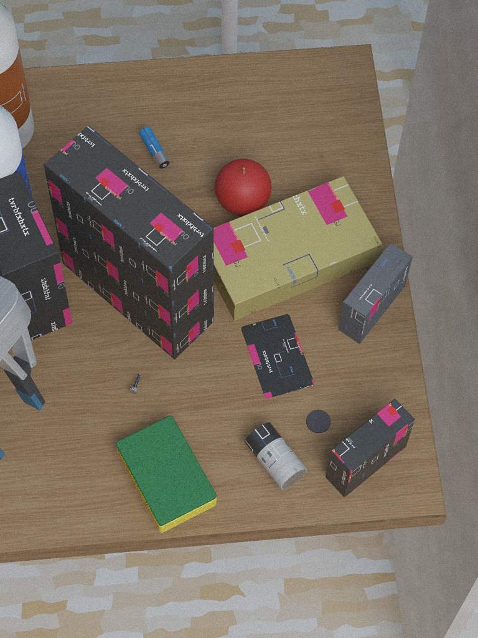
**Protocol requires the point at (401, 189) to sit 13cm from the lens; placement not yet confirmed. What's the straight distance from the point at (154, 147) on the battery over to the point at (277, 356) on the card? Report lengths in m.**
approximately 0.28 meters

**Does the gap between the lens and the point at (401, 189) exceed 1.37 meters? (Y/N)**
Y

